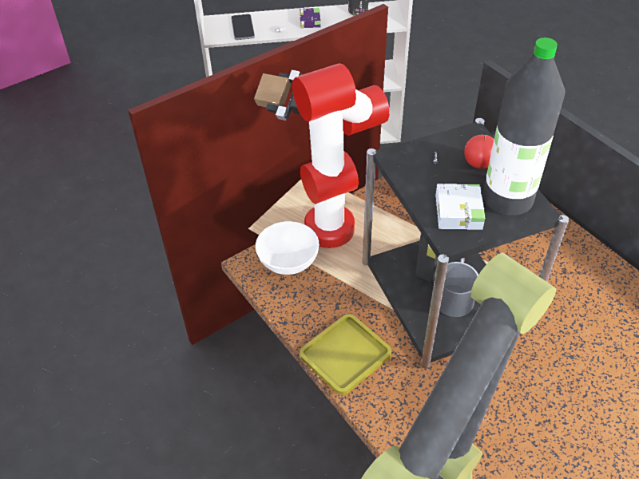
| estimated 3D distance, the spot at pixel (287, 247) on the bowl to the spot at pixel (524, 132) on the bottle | 66.7 centimetres |
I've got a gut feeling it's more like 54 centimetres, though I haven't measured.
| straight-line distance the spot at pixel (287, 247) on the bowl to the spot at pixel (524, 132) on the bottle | 66.7 centimetres |
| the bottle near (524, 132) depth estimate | 112.4 centimetres |
